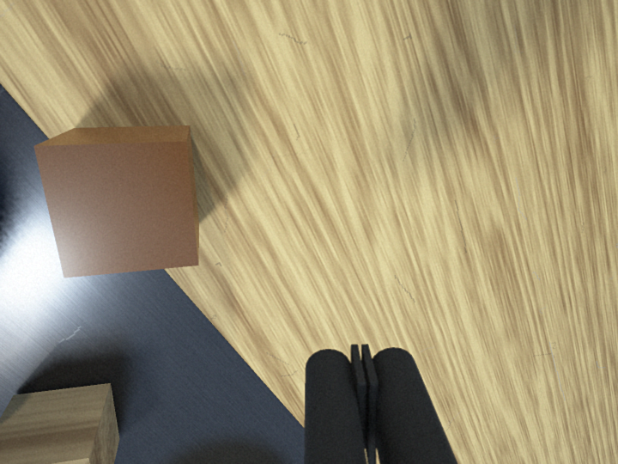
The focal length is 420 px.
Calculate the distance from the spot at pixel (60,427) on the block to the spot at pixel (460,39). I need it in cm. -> 20
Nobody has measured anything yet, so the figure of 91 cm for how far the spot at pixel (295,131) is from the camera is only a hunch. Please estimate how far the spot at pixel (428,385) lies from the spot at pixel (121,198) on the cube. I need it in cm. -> 17.3
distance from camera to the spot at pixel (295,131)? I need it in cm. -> 15.4
